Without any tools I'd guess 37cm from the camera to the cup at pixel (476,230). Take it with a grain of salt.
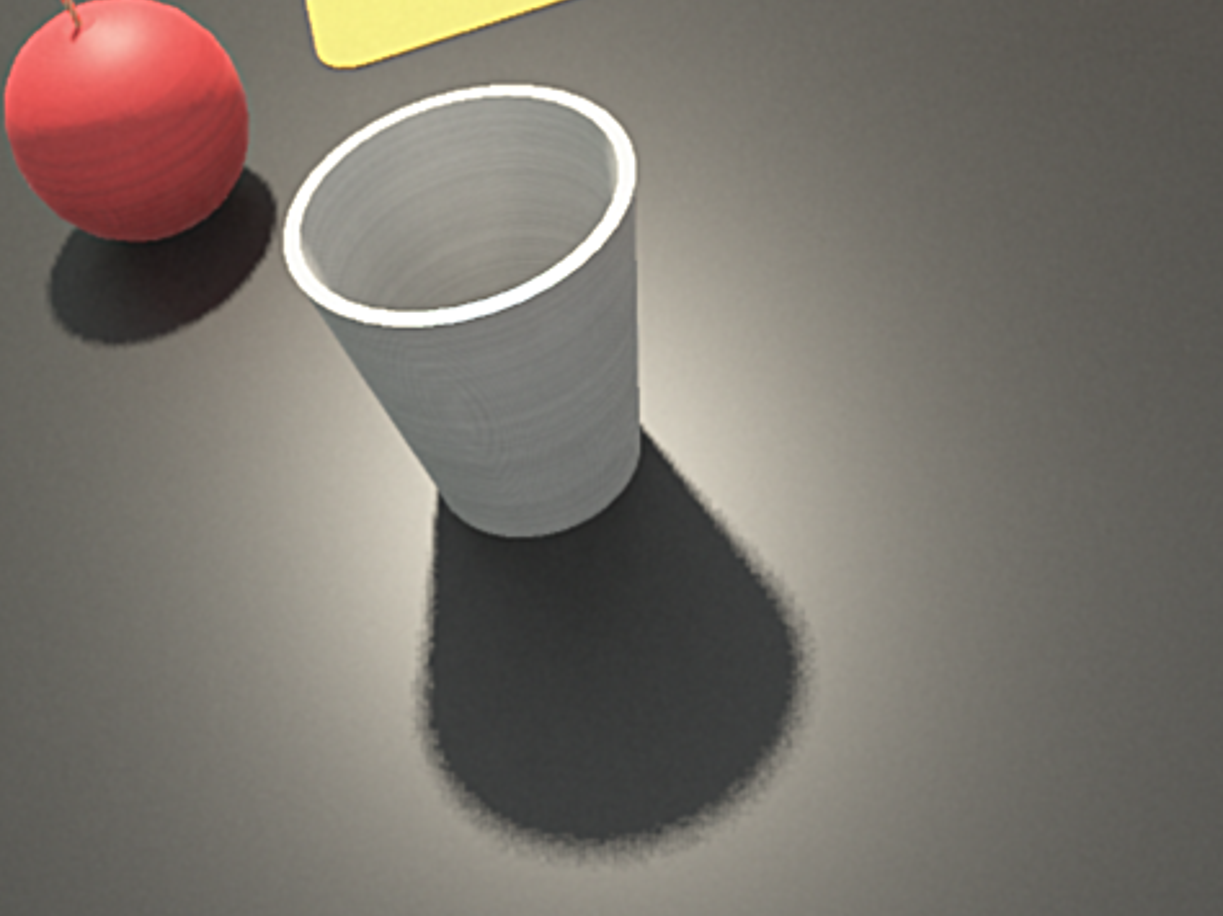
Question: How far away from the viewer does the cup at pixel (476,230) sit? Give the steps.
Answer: Actual size ≈ 9.4 cm
Edge pixels: (457, 95), (466, 520)
Size in pixels = √((466 − 457)² + (520 − 95)²) = 425 px
Focal length ≈ 1390 px
Distance = focal length × actual size ÷ size in pixels = 1390 × 9.4 ÷ 425 = 30.7 cm
